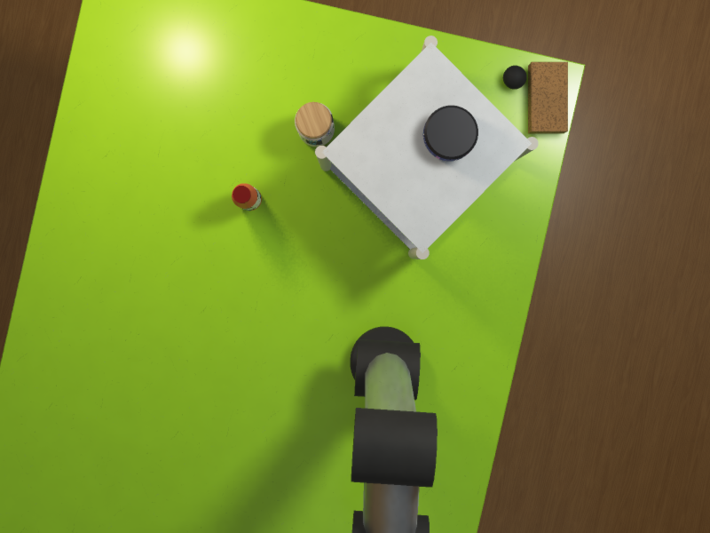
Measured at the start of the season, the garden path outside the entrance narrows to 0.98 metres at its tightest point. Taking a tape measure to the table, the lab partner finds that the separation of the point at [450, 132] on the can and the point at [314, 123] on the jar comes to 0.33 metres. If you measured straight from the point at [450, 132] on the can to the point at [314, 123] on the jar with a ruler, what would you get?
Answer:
0.33 metres
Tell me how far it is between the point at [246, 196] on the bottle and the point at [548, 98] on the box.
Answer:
0.71 metres
